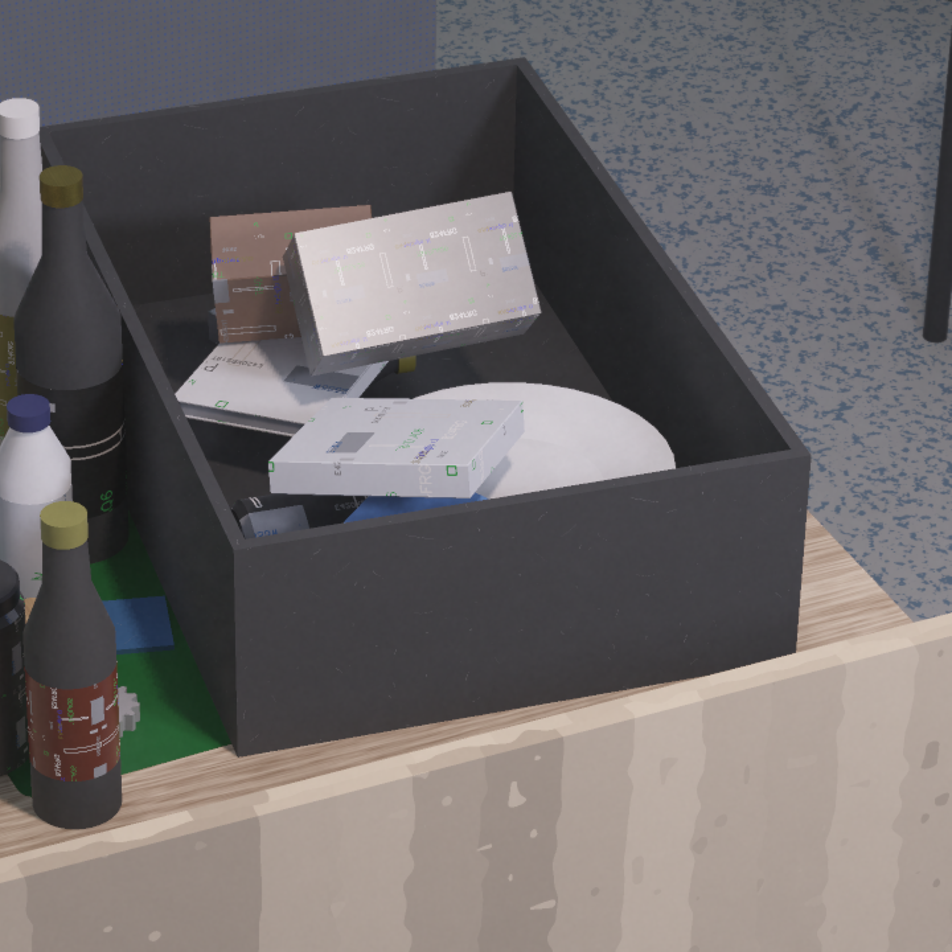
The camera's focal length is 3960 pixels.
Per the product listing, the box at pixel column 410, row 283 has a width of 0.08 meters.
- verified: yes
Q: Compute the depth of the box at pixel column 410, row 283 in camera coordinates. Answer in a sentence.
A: The depth is 2.23 meters.
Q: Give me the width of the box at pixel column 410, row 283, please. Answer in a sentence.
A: It's 0.08 meters.
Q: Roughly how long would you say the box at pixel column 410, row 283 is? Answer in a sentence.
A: It's 0.14 meters long.
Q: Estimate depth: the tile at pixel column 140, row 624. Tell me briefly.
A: 2.18 meters.
